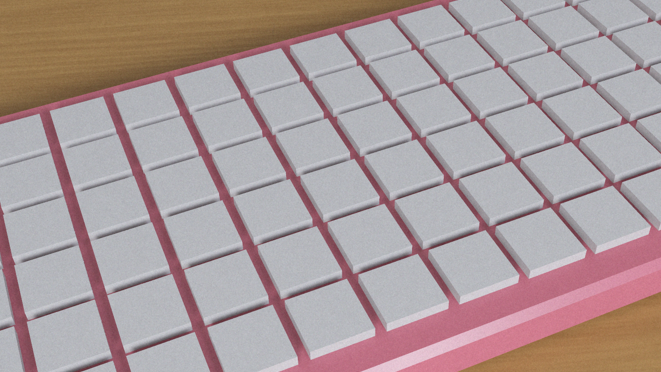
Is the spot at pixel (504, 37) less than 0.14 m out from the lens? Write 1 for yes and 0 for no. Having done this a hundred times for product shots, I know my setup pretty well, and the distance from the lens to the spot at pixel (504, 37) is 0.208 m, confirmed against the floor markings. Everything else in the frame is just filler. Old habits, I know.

0

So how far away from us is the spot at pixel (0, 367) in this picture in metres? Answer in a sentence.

The distance from the camera to the spot at pixel (0, 367) is 0.146 m.

